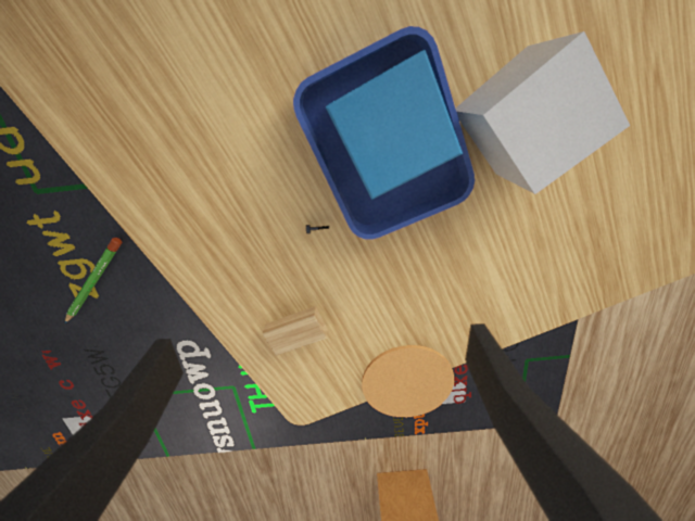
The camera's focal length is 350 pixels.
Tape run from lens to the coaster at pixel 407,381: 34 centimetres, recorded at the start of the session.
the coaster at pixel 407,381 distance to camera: 34 centimetres
